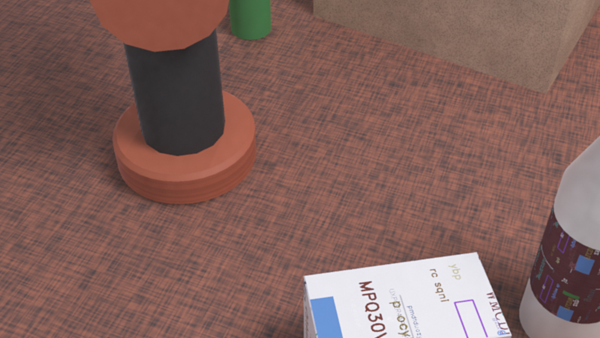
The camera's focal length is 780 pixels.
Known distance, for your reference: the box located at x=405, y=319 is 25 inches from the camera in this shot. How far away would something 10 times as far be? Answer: 250 inches
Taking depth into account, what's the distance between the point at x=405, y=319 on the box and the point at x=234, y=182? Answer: roughly 11.8 inches
